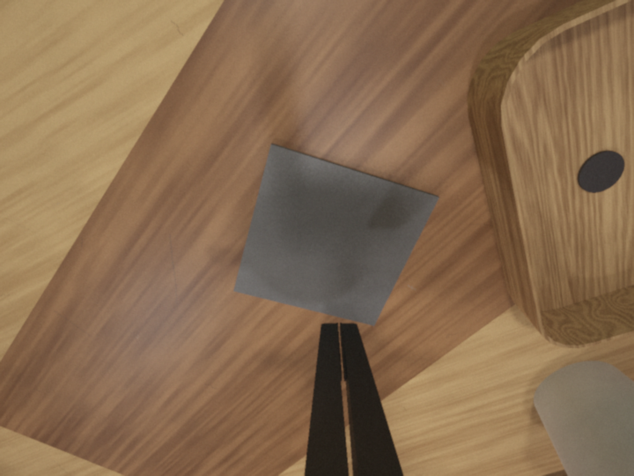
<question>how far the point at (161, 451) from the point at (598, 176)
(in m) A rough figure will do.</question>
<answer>0.35 m</answer>
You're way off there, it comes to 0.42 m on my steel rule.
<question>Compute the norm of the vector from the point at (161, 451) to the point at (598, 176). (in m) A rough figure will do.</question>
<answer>0.42 m</answer>
